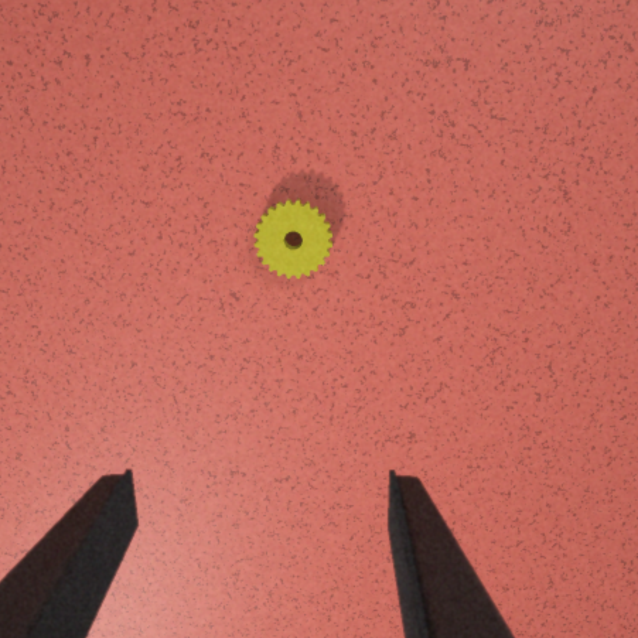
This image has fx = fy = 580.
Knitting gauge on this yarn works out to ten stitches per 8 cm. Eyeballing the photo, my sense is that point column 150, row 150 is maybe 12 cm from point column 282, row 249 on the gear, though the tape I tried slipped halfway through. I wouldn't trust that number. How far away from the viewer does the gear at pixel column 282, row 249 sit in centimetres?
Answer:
30.3
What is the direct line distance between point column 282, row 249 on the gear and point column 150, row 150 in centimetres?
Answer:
8.6
